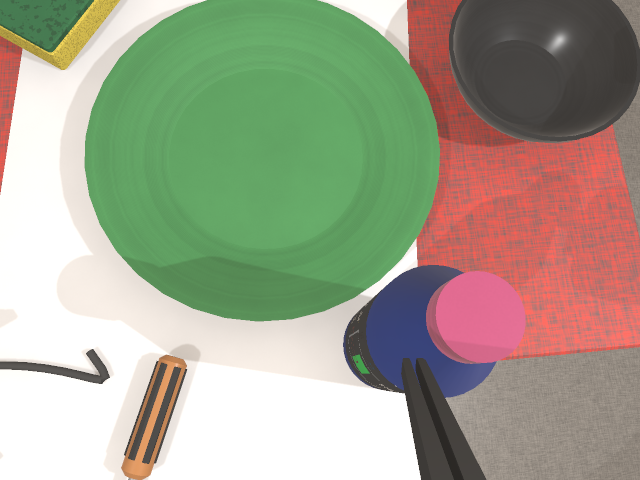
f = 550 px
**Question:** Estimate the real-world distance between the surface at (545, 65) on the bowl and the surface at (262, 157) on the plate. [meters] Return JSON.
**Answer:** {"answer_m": 0.22}

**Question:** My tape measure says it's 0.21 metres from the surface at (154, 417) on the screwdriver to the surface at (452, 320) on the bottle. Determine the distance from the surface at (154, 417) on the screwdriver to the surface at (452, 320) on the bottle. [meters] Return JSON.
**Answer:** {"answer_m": 0.21}

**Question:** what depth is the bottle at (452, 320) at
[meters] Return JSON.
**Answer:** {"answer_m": 0.178}

